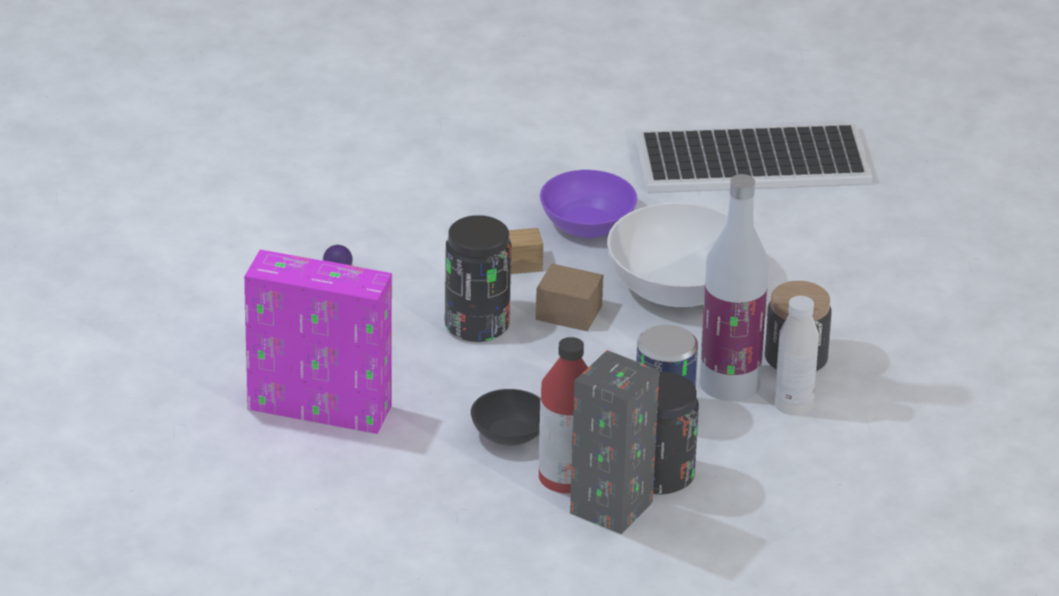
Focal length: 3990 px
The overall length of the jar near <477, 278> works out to 0.16 meters.
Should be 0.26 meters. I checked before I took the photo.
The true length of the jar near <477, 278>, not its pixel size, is 0.26 meters.
